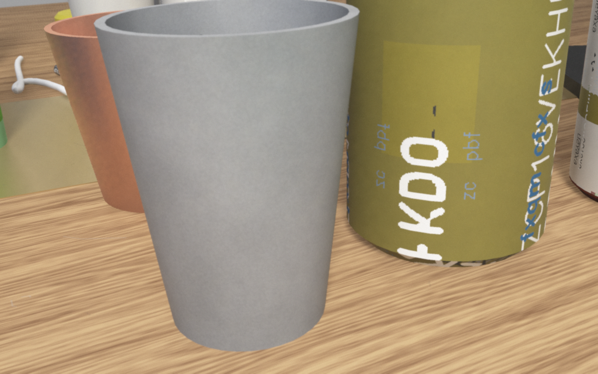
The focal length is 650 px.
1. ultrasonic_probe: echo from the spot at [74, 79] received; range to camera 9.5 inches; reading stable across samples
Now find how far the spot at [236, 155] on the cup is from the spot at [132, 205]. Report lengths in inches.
5 inches
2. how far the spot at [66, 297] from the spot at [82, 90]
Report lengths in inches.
3.1 inches
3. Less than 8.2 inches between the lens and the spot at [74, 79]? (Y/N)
N
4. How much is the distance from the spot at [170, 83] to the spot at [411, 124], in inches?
3.3 inches
